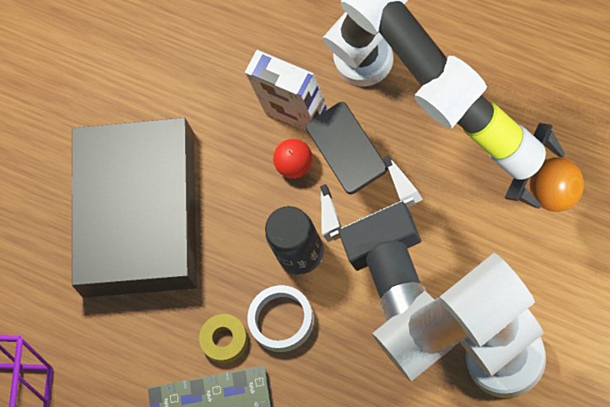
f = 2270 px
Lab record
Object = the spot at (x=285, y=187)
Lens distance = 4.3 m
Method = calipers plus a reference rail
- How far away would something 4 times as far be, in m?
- 17.2 m.
